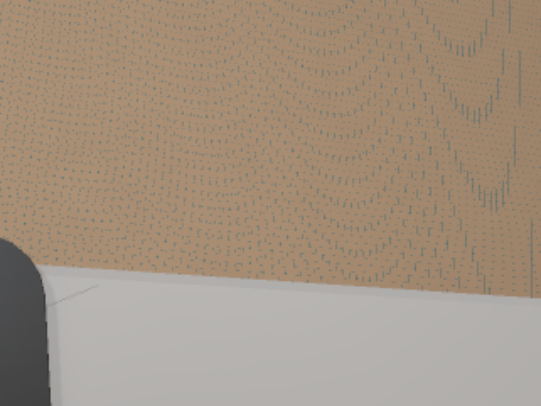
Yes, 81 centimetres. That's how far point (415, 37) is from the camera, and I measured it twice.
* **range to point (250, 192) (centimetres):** 71.9
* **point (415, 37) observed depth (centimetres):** 81
